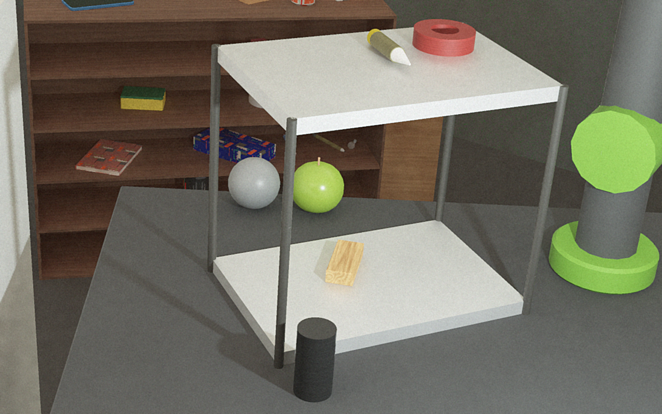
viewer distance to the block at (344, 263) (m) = 1.33
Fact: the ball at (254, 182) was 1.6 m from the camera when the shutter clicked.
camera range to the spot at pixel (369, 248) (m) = 1.53
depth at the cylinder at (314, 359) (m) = 1.23
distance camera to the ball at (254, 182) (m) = 1.6
